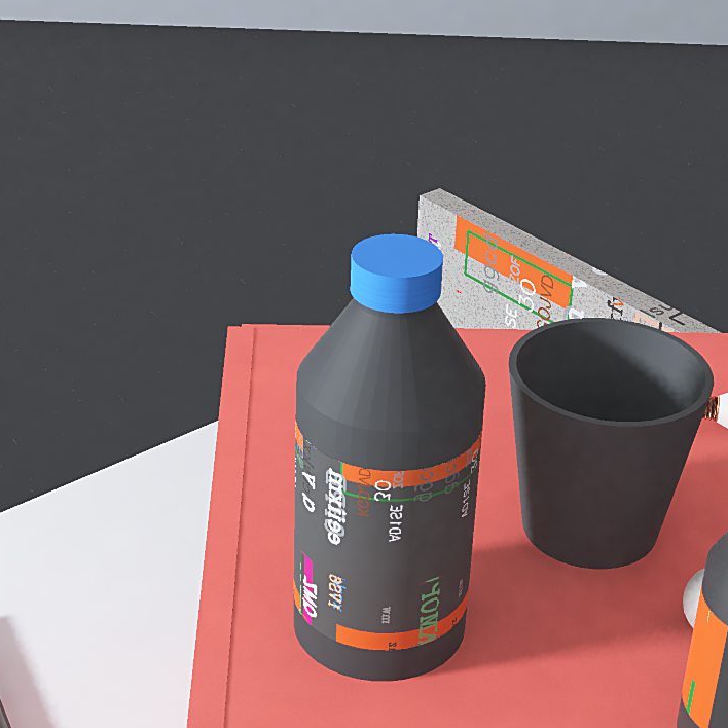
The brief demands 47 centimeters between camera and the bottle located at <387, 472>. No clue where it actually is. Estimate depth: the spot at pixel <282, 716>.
56 centimeters

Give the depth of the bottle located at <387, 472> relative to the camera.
53 centimeters

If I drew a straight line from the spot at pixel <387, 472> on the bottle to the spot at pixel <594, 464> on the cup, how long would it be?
11 centimeters

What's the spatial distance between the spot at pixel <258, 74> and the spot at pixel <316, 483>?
305 centimeters

